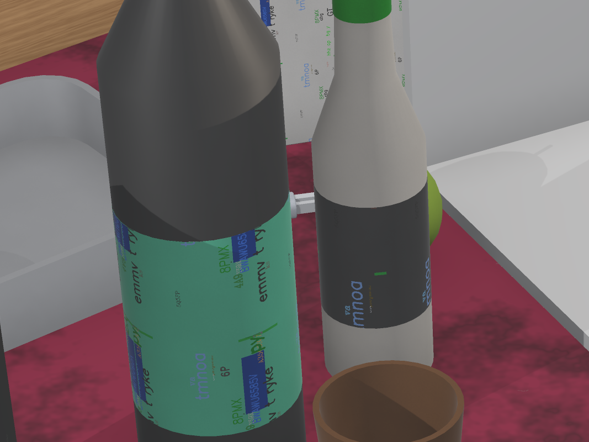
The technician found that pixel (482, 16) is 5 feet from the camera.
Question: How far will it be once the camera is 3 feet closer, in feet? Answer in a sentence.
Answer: That would be 2 feet.

